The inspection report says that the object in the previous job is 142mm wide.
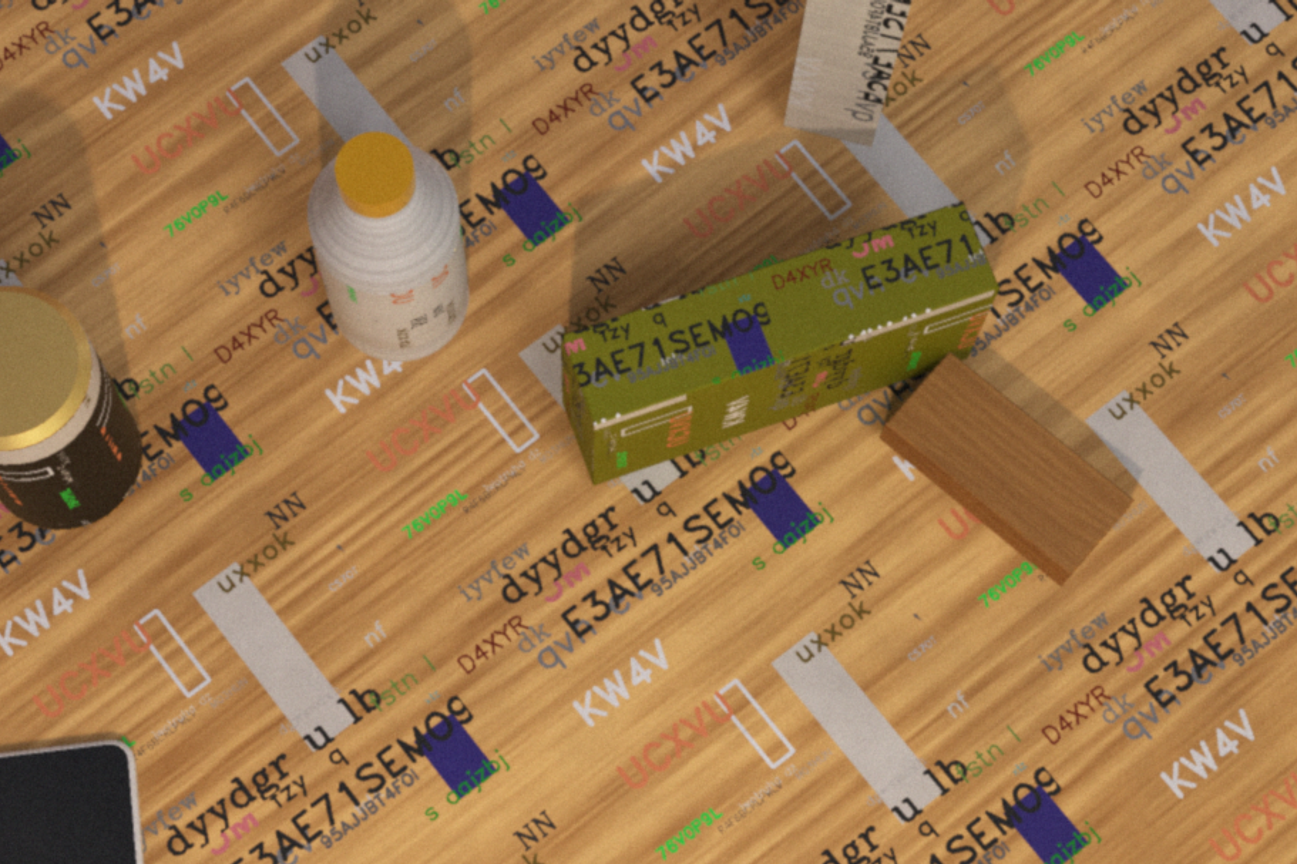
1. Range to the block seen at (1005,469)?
Maybe 1034mm.
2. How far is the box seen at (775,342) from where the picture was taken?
Close to 980mm.
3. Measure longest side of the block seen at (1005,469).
Roughly 98mm at its longest.
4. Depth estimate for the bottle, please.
The bottle sits about 966mm away.
